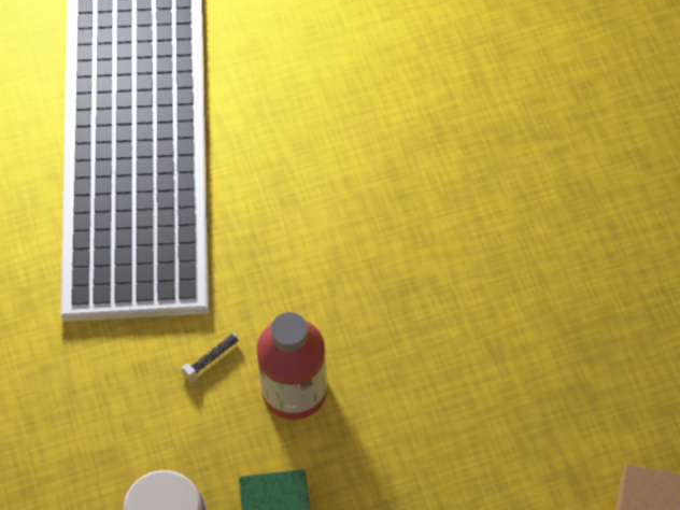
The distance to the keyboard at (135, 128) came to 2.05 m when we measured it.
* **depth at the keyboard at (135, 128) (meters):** 2.05
